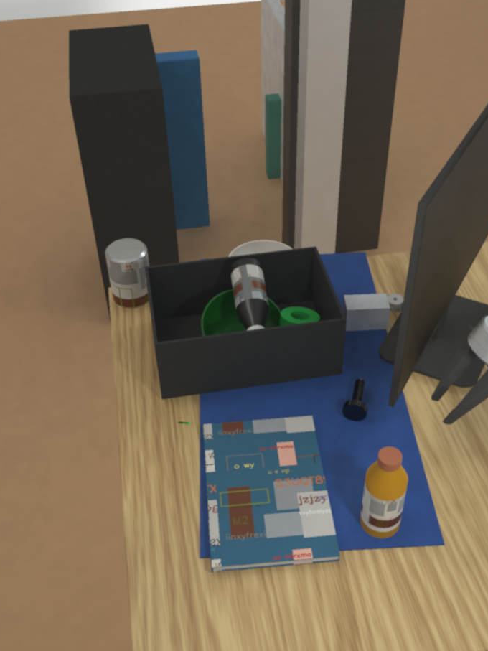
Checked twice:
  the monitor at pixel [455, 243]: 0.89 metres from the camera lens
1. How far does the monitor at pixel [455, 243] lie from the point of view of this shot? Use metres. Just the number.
0.89
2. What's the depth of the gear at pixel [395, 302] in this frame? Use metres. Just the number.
1.086
